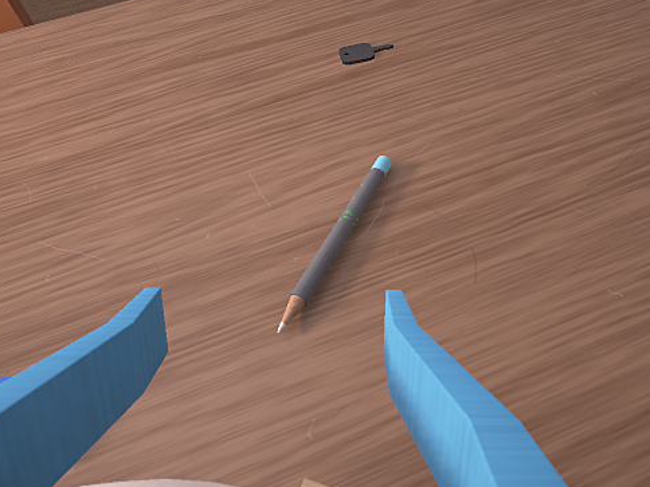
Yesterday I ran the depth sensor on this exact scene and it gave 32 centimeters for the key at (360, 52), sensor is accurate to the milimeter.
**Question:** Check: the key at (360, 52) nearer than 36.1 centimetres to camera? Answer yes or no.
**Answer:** Yes.

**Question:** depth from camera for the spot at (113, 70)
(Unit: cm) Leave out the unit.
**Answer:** 36.6

